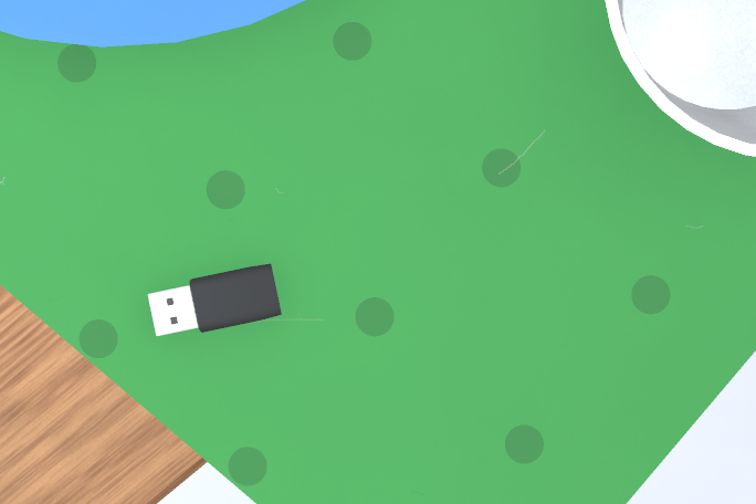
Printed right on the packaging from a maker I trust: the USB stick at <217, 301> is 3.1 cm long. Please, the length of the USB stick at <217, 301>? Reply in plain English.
The true length of the USB stick at <217, 301>, not its pixel size, is 3.1 cm.
